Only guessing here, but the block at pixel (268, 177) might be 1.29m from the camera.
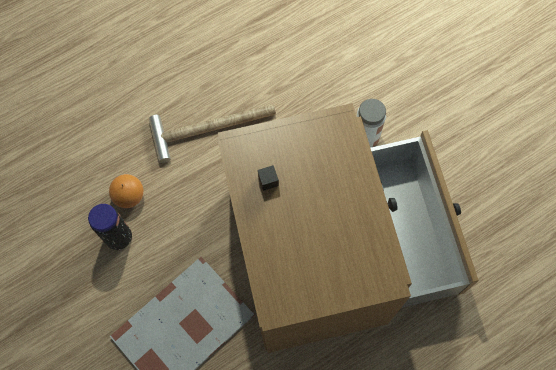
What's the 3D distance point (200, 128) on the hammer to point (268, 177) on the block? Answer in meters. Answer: 0.42m
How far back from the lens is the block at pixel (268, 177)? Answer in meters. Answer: 1.25m
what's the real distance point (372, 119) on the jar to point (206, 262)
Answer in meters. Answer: 0.46m
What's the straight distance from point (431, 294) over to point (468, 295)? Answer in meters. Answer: 0.14m
